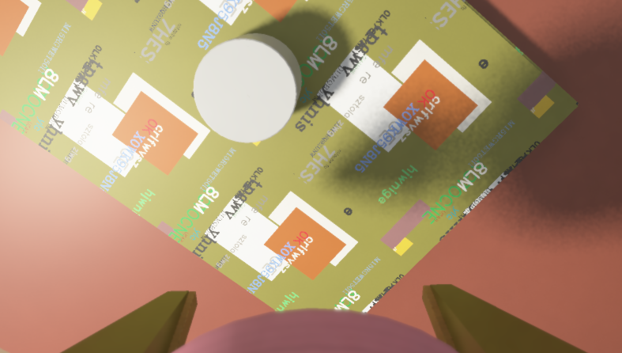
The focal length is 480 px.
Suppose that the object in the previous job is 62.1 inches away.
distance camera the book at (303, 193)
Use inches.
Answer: 7.9
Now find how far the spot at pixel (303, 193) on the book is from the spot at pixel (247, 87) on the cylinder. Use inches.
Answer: 2.3
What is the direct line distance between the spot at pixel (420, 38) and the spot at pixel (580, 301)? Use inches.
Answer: 5.7
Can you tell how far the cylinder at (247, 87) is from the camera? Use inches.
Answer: 6.3
